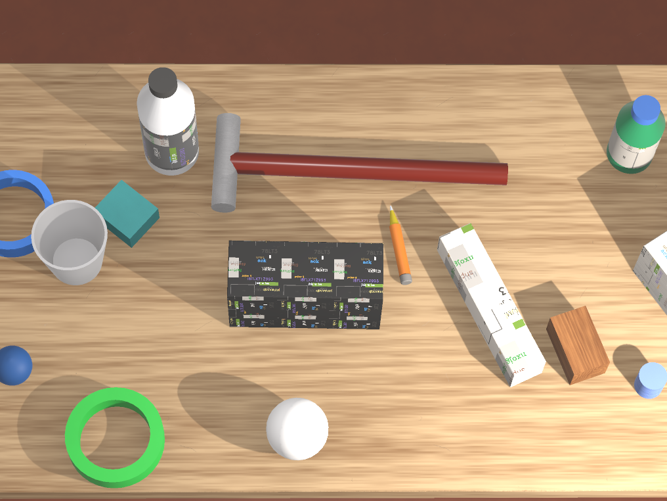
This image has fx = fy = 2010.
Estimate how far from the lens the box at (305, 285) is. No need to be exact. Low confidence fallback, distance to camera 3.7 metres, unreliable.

The distance from the camera to the box at (305, 285) is 2.1 metres.

